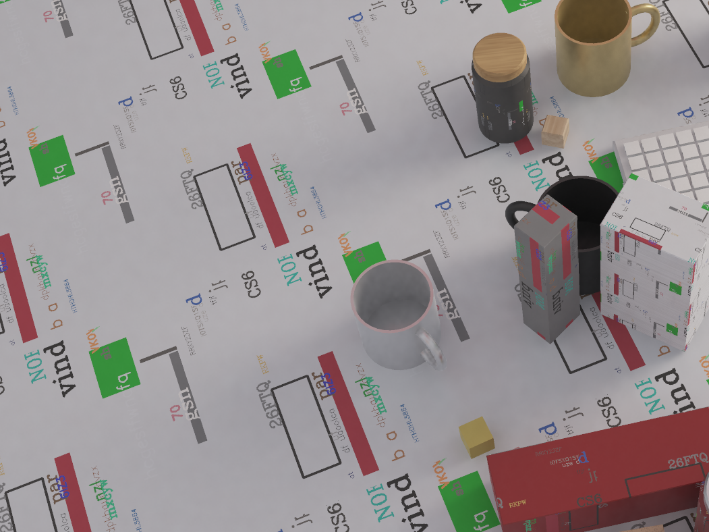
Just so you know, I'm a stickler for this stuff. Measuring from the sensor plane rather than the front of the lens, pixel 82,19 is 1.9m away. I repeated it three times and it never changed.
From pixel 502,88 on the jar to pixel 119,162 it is 0.47m.
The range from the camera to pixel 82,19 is 1.9m.
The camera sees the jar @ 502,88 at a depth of 1.62m.
